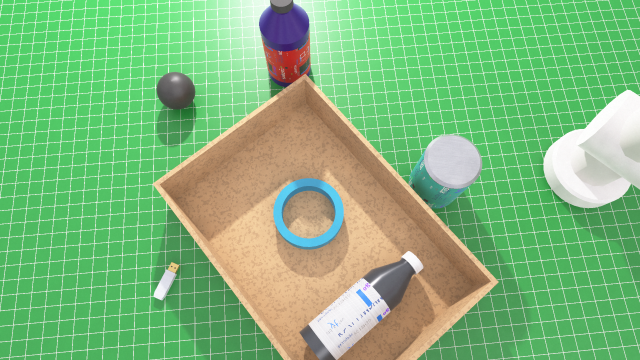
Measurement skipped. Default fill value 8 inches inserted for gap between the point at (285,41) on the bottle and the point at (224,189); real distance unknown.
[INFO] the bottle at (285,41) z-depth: 24 inches.
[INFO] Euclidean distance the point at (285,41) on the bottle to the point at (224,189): 9 inches.
